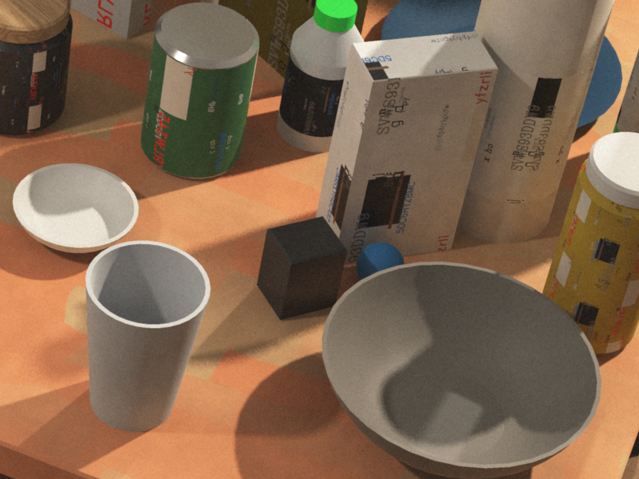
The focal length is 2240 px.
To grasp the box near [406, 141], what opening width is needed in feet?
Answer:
0.3
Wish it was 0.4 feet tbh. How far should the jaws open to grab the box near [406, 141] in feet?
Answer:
0.3
